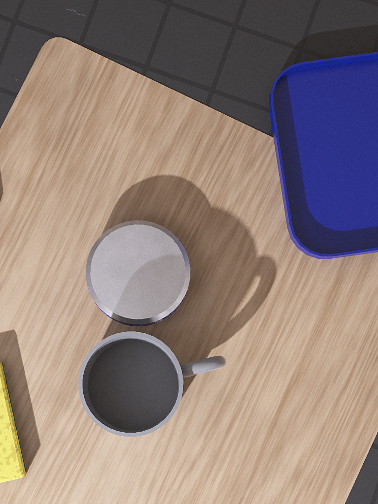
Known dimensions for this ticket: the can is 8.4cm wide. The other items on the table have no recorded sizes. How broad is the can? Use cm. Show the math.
Real span = 8.4 cm (as stated)
There's nothing to calculate: the width is 8.4 cm.
